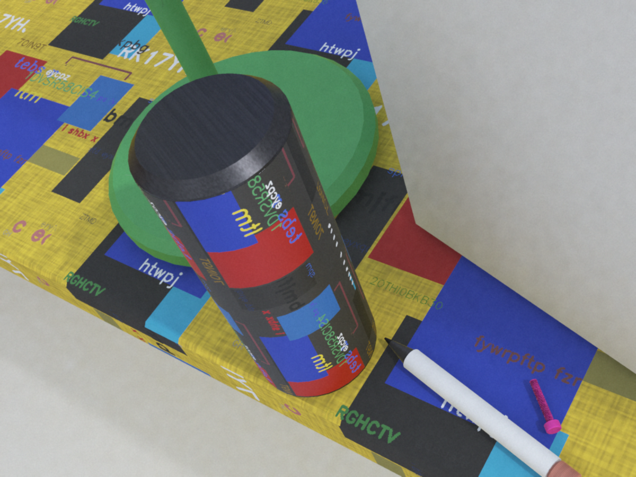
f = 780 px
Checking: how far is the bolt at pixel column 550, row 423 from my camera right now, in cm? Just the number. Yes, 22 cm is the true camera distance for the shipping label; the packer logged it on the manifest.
28.4
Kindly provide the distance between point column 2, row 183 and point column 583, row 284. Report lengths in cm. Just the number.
34.3
